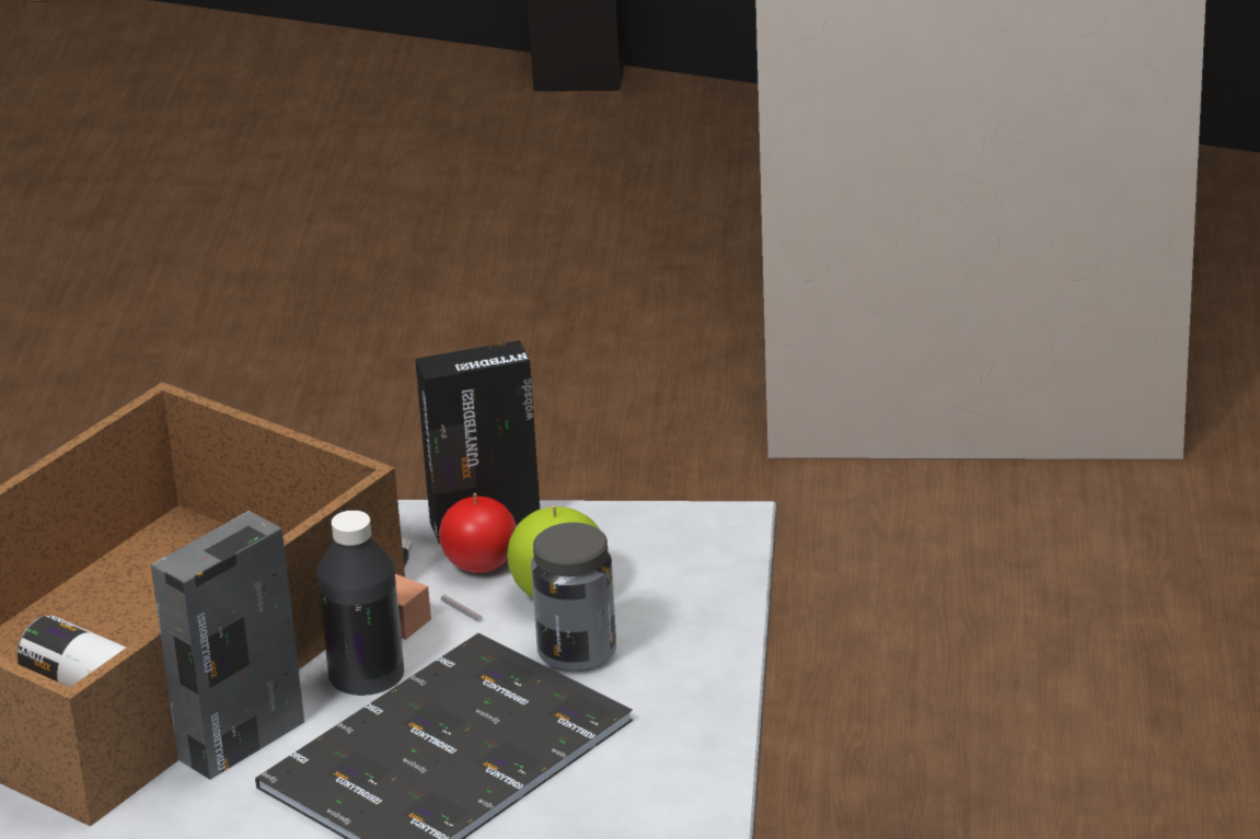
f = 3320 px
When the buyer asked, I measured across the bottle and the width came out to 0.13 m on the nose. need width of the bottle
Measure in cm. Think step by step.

Real span = 13.0 cm, as given
Answer: 13.0 cm
